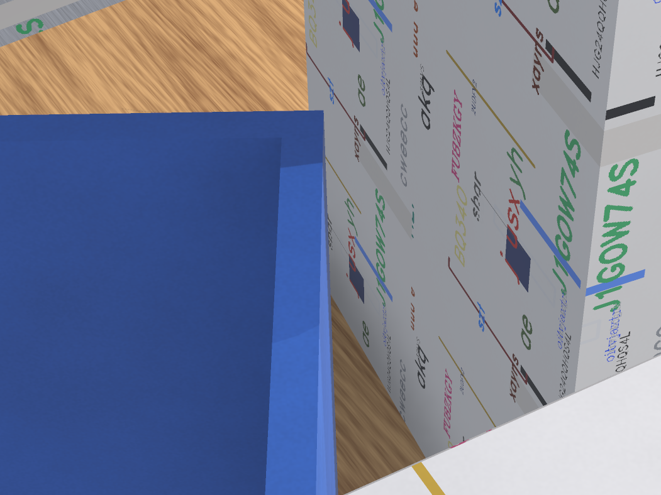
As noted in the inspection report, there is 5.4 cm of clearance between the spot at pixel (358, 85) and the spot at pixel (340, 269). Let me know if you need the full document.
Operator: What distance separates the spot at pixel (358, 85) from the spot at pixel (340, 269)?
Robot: 5.4 cm
